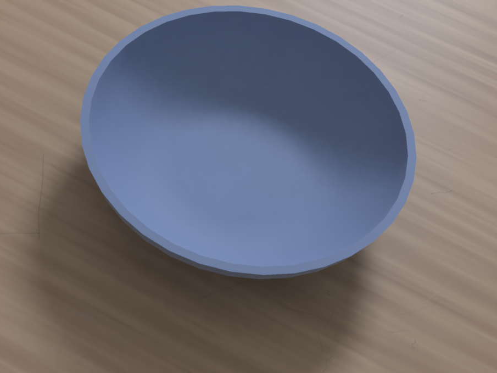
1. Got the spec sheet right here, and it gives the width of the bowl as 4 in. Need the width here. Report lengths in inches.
4 in.
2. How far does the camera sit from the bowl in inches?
12.2 in.
